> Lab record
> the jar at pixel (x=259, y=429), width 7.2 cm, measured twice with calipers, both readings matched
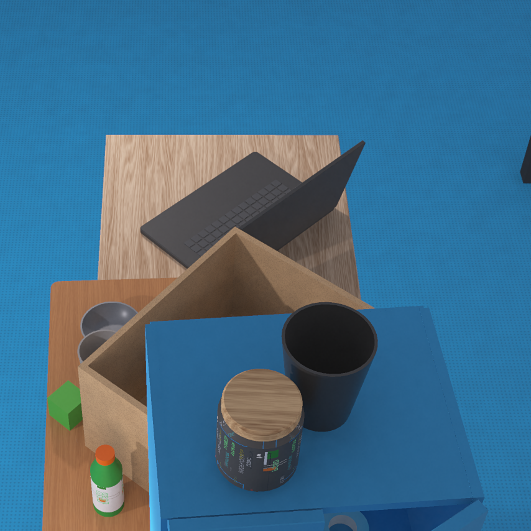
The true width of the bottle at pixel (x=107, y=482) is 4.6 cm.
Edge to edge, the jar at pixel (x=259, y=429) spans 7.2 cm.
